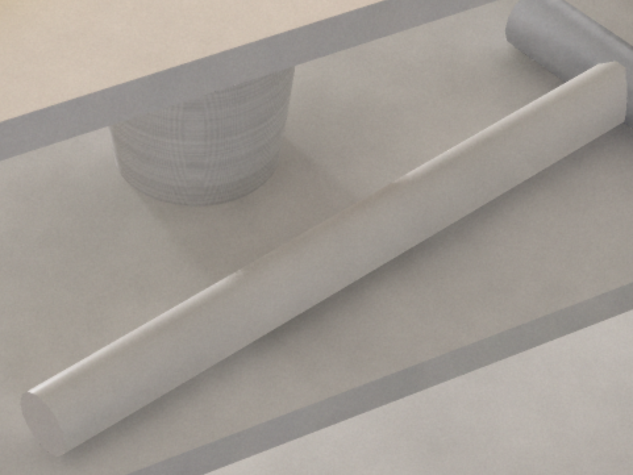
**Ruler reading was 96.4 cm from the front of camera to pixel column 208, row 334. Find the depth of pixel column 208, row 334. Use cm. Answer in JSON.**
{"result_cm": 96.4}

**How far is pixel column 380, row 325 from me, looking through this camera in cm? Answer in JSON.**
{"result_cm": 99.9}

